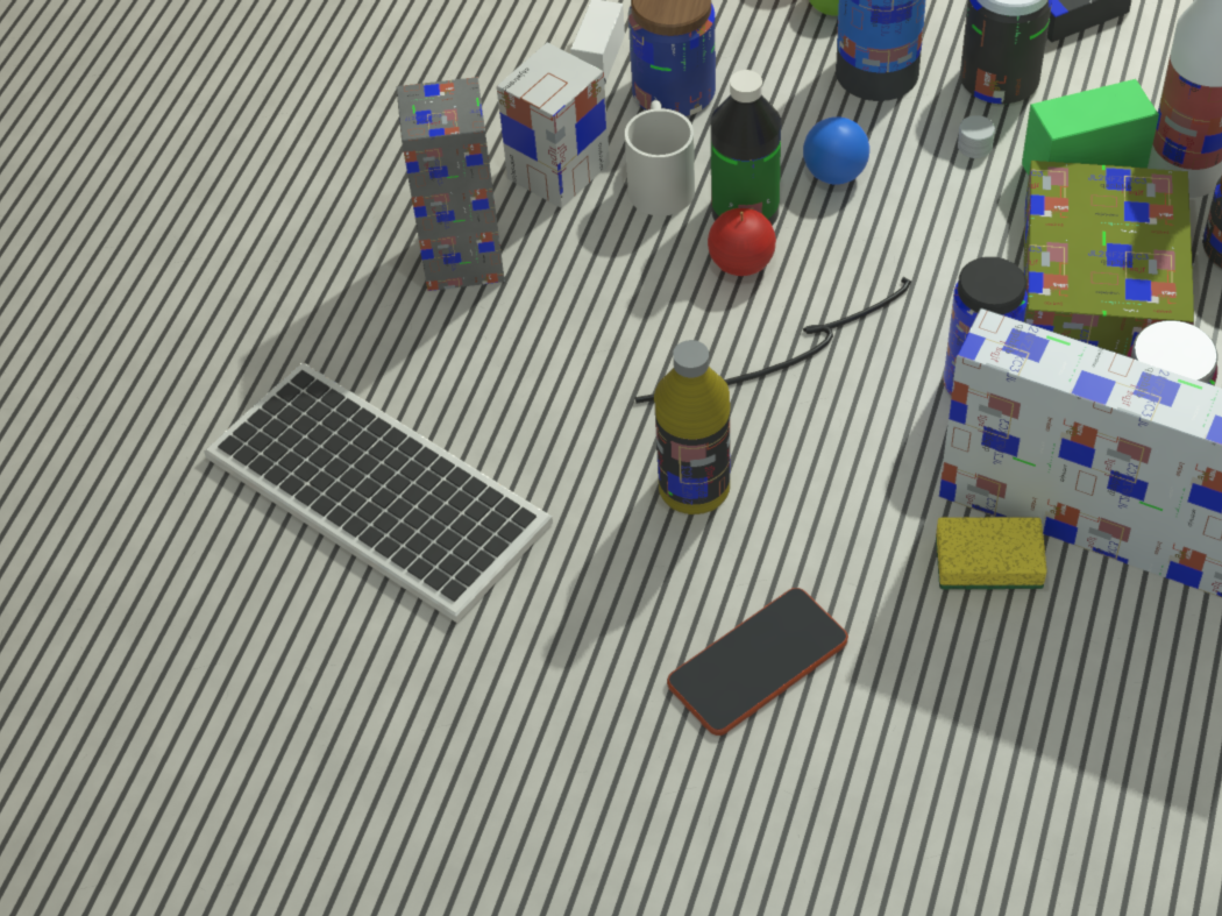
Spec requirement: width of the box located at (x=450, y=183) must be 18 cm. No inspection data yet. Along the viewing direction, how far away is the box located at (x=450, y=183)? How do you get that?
Real size ≈ 7.3 cm
Edges: (410, 189), (490, 178)
Apparent size = √((490 − 410)² + (189 − 178)²) = 81 px
Focal length ≈ 2130 px
Depth = focal length × real size / apparent size = 2130 × 7.3 / 81 = 192.0 cm
